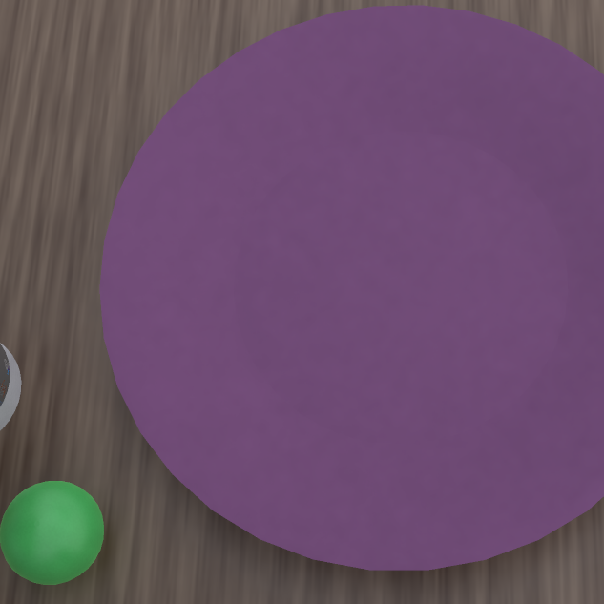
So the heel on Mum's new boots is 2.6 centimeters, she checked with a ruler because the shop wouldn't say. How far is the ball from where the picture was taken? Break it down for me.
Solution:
True size: about 3.7 cm
Edge pixels: (0, 532), (103, 532)
Size in pixels = 103 - 0 = 103 px
Focal length: about 1220 px
Depth = focal length * true size / size in pixels = 1220 * 3.7 / 103 = 43.8 cm
